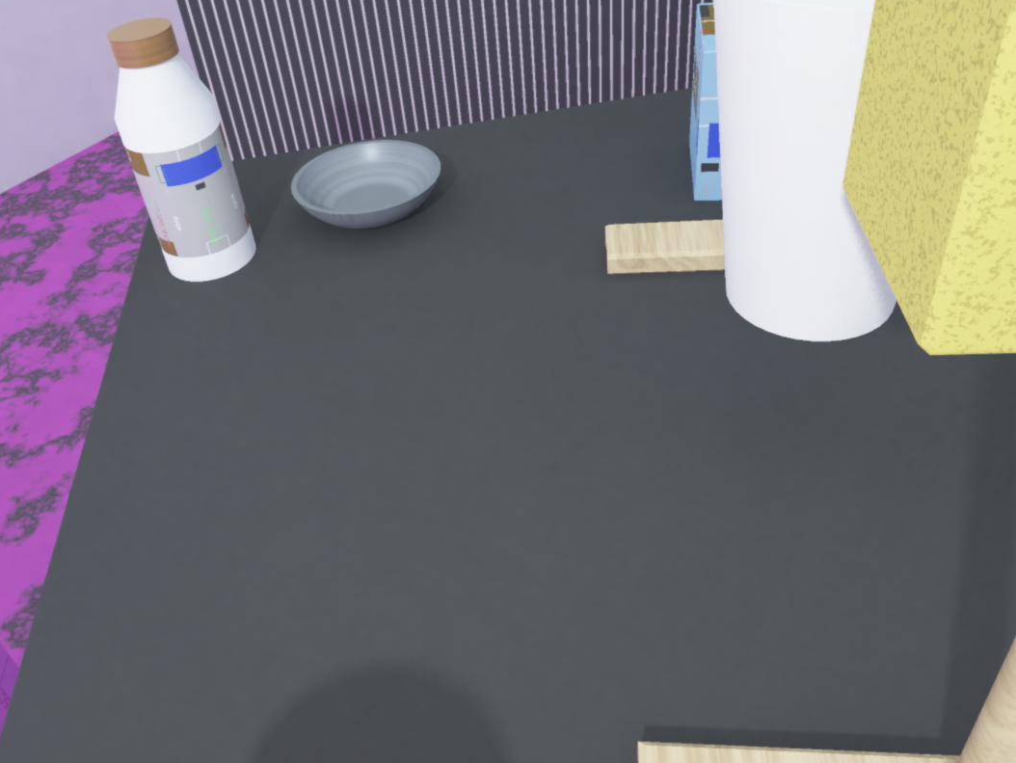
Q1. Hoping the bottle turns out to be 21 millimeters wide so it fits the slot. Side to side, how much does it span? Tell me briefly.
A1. The width of the bottle is 46 millimeters.

